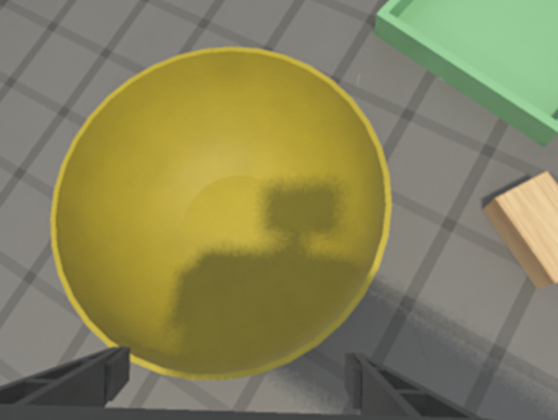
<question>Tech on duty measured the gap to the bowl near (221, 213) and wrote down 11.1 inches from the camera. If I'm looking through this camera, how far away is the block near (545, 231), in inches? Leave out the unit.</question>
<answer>9.5</answer>
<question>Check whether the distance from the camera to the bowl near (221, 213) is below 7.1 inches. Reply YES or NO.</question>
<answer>NO</answer>
